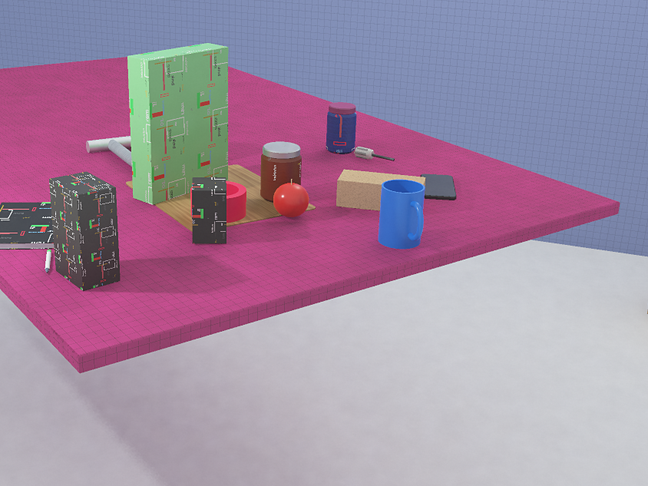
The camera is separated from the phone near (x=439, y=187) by 1.9 metres.
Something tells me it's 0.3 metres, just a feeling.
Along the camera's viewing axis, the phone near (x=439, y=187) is 1.9 metres out.
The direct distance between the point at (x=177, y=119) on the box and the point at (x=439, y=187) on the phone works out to 0.6 metres.
